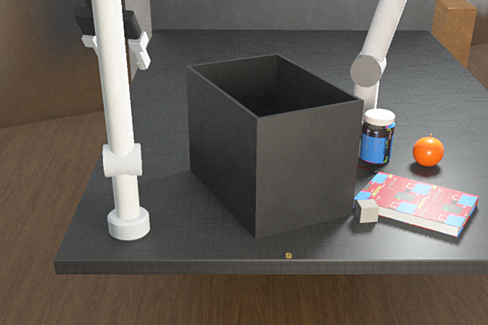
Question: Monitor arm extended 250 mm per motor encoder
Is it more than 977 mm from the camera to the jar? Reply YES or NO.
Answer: YES

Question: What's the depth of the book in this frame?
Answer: 1193 mm

